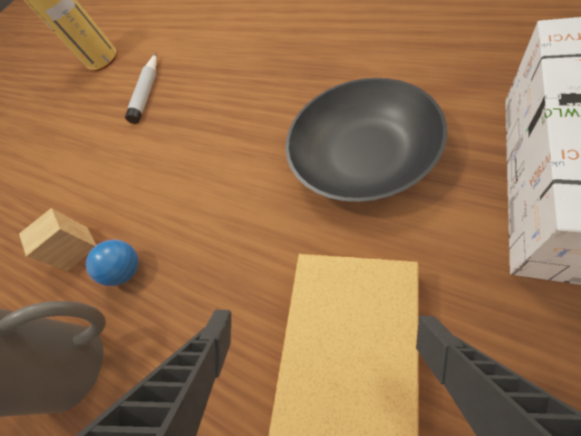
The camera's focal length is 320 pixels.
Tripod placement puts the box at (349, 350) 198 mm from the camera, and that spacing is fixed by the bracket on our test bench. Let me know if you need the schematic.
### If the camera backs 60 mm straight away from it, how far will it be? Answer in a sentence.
That would be 258 mm.

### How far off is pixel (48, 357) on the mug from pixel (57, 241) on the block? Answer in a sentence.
It comes to 114 mm.

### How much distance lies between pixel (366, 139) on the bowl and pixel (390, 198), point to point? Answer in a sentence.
It comes to 65 mm.

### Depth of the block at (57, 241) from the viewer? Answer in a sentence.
The camera is 294 mm from the block at (57, 241).

